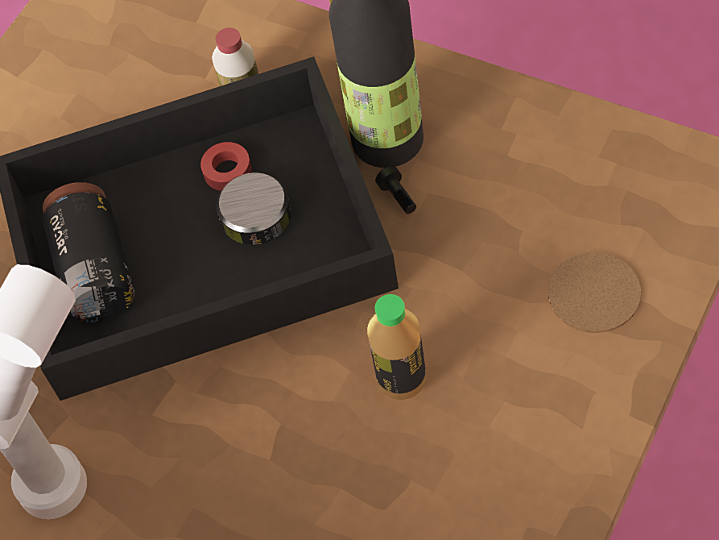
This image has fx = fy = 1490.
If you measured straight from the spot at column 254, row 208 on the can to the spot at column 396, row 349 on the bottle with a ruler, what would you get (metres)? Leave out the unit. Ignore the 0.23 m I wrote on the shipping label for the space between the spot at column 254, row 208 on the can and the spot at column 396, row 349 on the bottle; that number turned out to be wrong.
0.3
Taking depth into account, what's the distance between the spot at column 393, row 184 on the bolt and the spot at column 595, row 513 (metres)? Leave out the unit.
0.46
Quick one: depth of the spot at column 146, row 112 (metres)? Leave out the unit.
1.77
